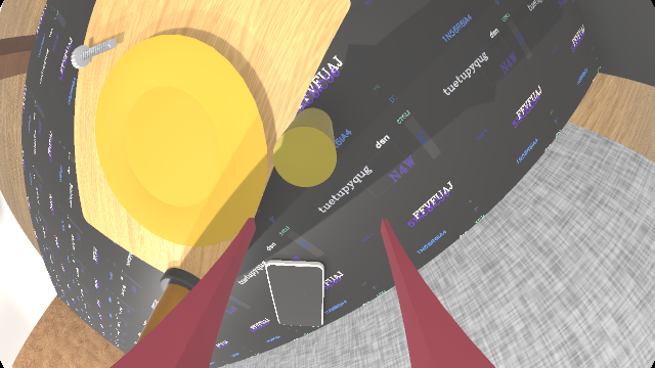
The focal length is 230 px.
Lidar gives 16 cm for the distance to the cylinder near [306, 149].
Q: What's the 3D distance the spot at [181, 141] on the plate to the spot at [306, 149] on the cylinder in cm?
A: 20.4 cm
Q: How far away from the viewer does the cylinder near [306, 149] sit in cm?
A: 16 cm
